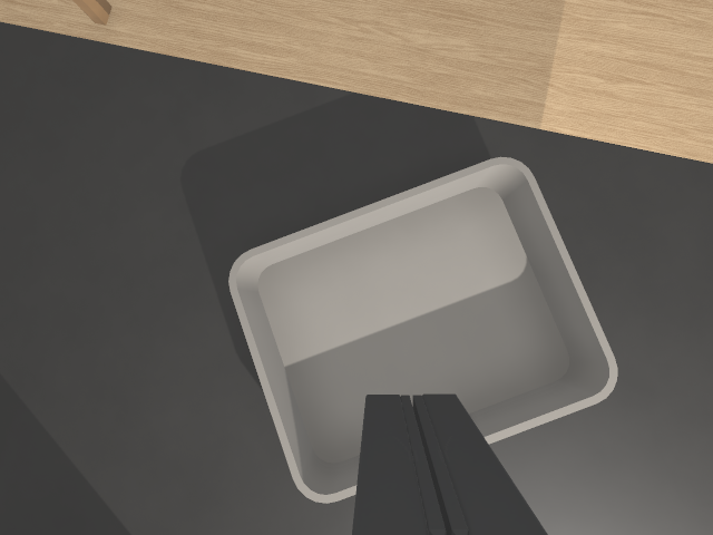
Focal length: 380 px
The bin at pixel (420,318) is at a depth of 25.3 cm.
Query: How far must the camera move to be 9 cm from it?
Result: 16.3 cm.
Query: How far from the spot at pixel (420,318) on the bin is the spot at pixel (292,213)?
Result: Around 11.4 cm.
